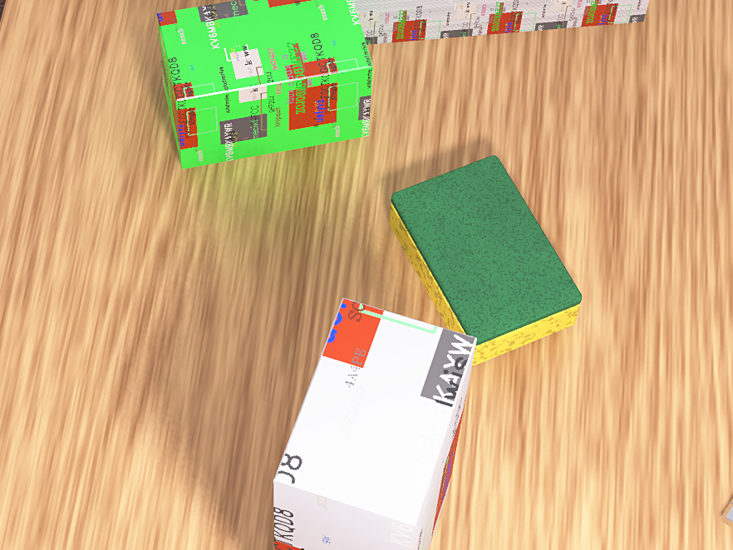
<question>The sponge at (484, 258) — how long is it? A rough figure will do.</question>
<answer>around 11 cm</answer>
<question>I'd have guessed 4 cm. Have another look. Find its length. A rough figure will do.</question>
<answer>around 11 cm</answer>
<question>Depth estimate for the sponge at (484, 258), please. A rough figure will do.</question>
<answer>around 105 cm</answer>
